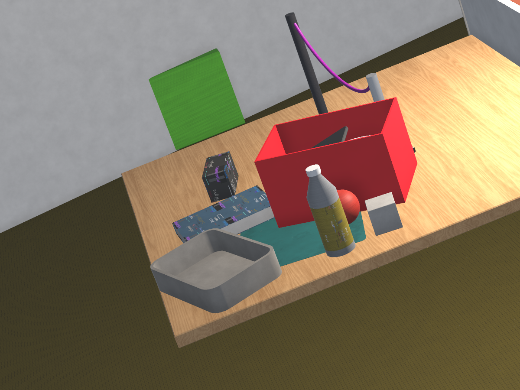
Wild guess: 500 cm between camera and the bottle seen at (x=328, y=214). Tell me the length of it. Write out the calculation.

Distance from the camera ≈ 297.1 cm
Endpoints: (311, 165), (343, 255)
Size in the image = √((343 - 311)² + (255 - 165)²) = 96 px
Focal length ≈ 1430 px
Physical size = distance from the camera × size in the image / focal length = 297.1 × 96 / 1430 = 19.9 cm
